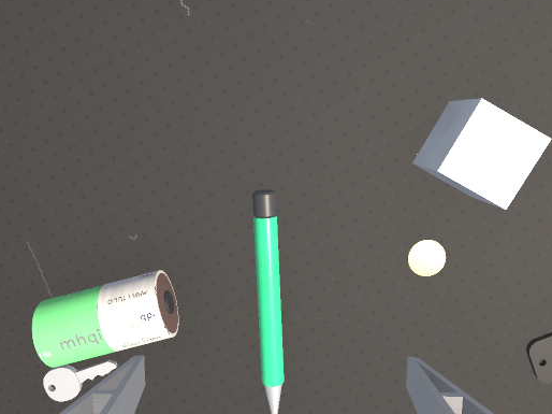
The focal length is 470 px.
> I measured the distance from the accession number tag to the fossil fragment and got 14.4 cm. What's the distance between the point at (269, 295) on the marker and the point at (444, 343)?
10 cm
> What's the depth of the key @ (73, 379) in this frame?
25.3 cm
